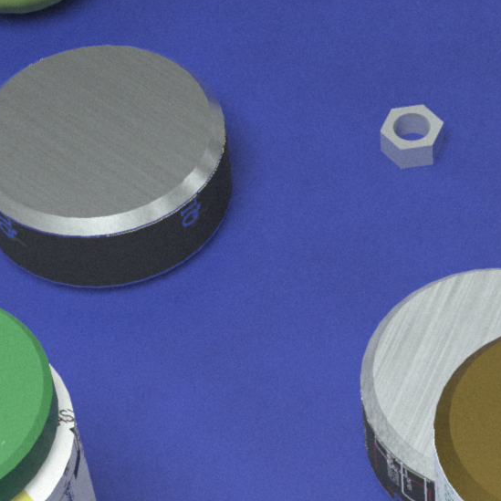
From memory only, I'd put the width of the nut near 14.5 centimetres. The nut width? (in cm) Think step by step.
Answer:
Distance from the camera ≈ 75.6 cm
Edge pixels: (380, 136), (443, 136)
Span in pixels = 443 - 380 = 63 px
Focal length ≈ 2200 px
Actual span = distance from the camera * span in pixels / focal length = 75.6 * 63 / 2200 = 2.2 cm
